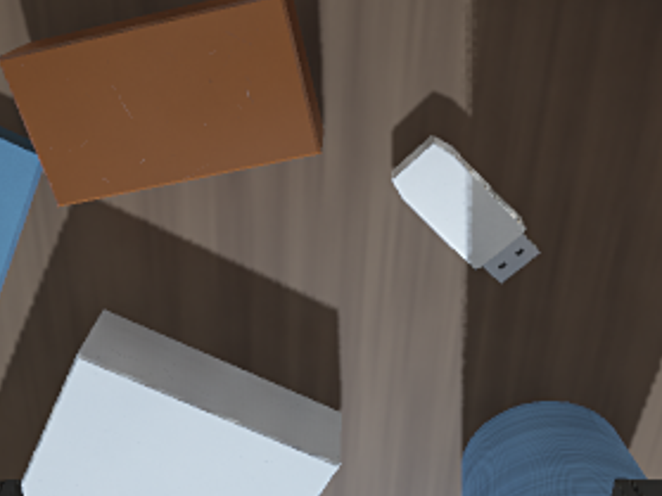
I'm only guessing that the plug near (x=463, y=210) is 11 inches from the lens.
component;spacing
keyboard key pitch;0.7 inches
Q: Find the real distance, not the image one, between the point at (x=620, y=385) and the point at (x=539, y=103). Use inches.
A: 3.8 inches
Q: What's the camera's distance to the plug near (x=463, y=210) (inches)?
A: 7.9 inches
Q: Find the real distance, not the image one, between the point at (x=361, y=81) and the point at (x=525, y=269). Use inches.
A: 2.9 inches
